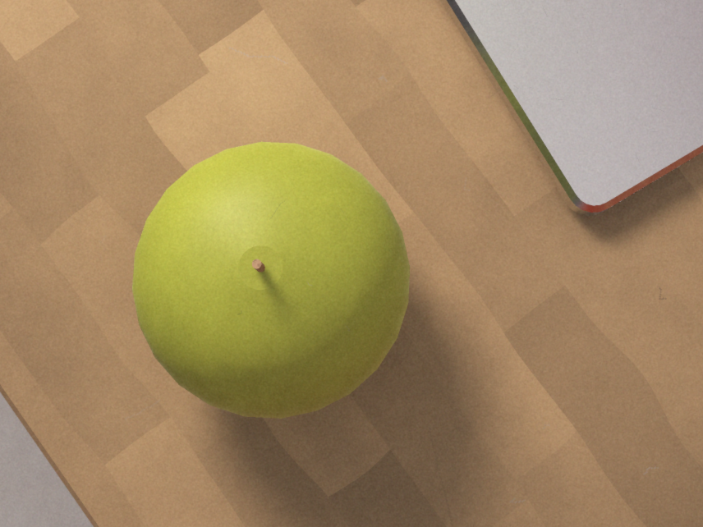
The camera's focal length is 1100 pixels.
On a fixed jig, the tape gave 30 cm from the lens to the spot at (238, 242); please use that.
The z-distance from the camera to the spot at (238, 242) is 30 cm.
